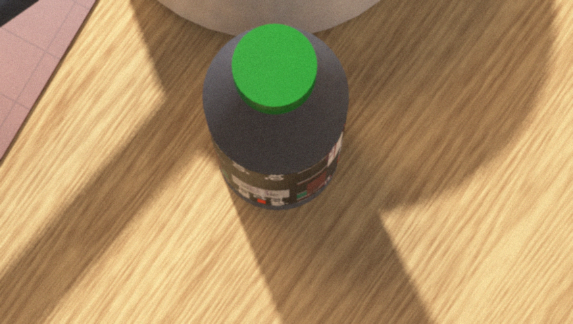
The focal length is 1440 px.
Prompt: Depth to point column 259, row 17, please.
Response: 63 centimeters

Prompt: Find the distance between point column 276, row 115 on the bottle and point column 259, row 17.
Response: 12 centimeters

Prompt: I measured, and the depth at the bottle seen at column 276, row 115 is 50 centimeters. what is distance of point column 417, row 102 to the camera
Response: 64 centimeters

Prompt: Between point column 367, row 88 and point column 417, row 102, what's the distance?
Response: 2 centimeters

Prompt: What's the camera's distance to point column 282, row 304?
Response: 62 centimeters

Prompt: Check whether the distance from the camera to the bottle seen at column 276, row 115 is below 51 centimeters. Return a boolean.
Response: true

